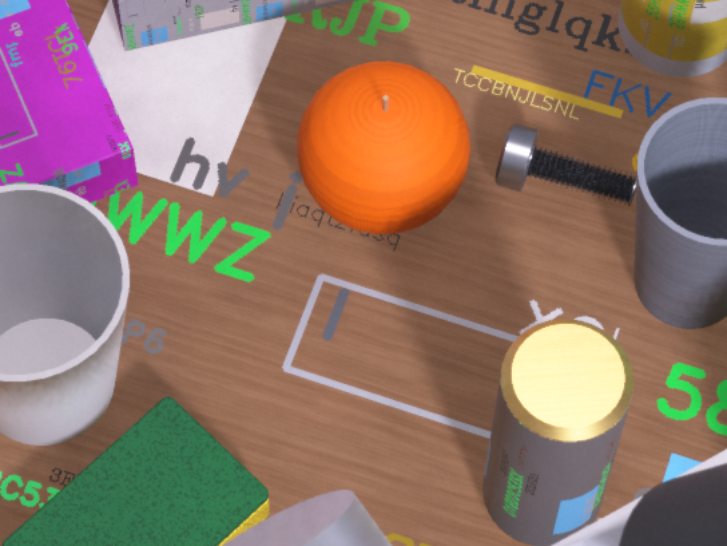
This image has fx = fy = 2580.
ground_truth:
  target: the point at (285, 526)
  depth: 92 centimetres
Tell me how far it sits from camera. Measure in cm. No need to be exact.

92 centimetres

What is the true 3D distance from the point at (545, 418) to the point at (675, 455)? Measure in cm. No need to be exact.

~19 centimetres

